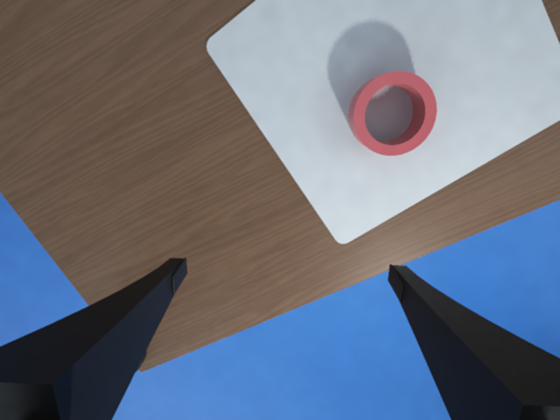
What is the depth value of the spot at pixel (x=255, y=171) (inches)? 19.9 inches.
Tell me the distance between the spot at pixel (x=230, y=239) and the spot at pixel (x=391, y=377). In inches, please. 62.7 inches.
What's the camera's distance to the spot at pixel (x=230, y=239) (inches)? 21.3 inches.
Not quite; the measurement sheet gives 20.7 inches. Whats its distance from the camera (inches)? 20.7 inches.
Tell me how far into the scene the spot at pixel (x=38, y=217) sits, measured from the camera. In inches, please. 21 inches.
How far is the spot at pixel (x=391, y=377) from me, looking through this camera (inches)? 65.9 inches.
